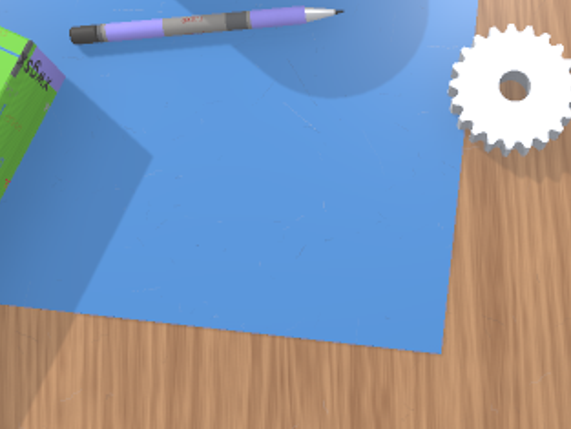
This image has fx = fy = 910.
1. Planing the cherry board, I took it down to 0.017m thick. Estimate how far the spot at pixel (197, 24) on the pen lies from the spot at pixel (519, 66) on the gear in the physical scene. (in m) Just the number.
0.152
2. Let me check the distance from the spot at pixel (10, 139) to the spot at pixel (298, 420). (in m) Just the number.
0.18
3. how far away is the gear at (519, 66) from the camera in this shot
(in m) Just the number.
0.421
